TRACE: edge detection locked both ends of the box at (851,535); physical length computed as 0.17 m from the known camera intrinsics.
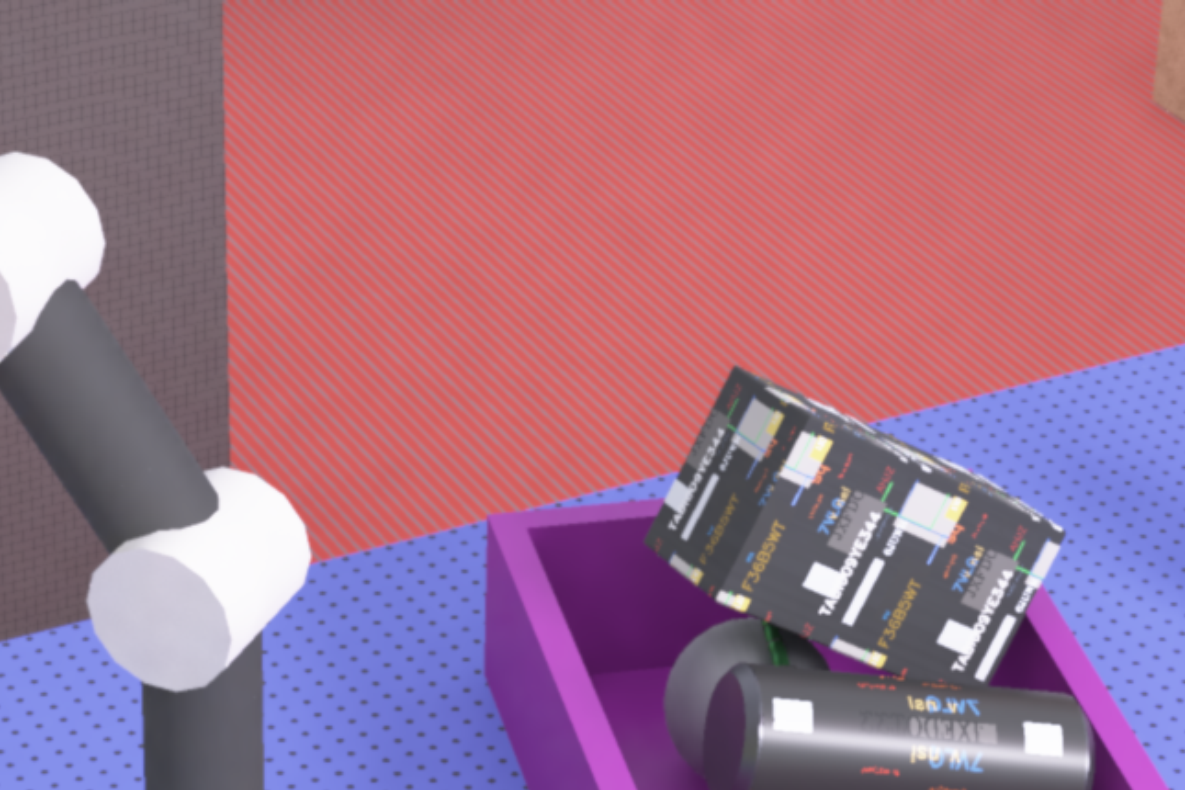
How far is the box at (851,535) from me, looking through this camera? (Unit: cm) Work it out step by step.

True size = 17.0 cm (as stated)
Endpoints: (684, 464), (1022, 617)
Size in the image = √((1022 - 684)² + (617 - 464)²) = 371 px
Focal length ≈ 4140 px
Depth = focal length × true size / size in the image = 4140 × 17.0 / 371 = 189.7 cm
